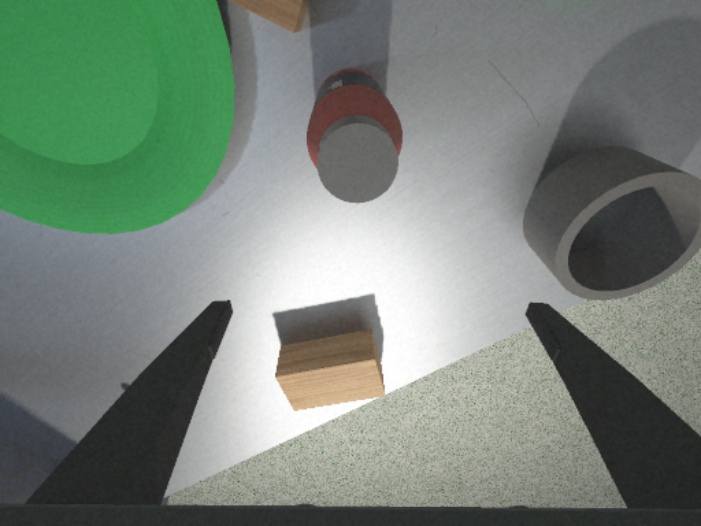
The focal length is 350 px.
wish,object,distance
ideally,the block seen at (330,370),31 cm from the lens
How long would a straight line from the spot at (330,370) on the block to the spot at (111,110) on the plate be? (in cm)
23.9 cm
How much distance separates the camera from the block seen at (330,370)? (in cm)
30.1 cm
